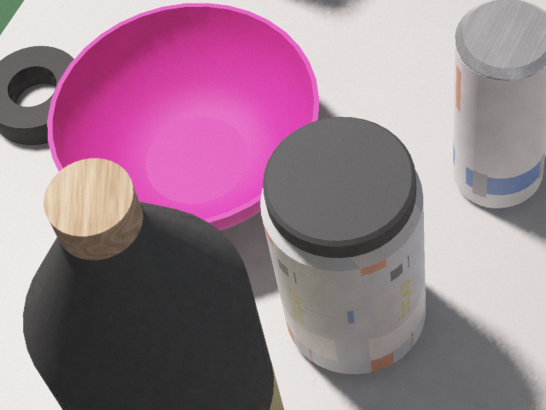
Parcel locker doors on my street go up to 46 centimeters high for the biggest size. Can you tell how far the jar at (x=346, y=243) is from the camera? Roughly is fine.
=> about 59 centimeters
